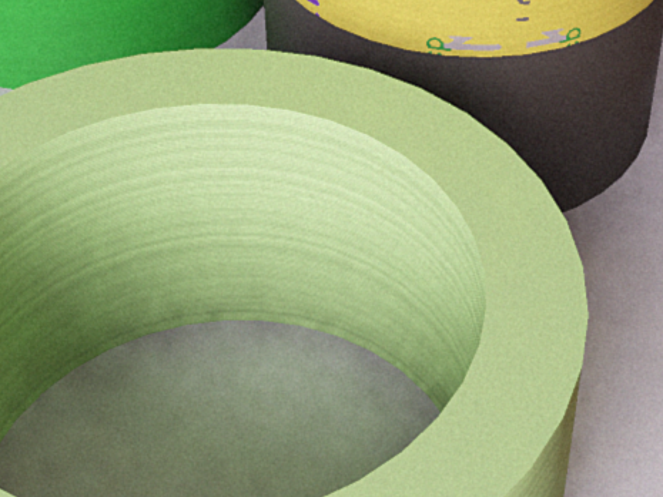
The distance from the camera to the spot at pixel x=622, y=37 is 26.2cm.
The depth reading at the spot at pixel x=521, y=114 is 26.3cm.
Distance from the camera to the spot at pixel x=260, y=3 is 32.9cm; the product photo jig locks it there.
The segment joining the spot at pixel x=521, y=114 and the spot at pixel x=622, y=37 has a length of 2.2cm.
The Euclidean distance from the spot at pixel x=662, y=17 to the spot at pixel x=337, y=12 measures 6.1cm.
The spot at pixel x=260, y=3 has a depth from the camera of 32.9cm.
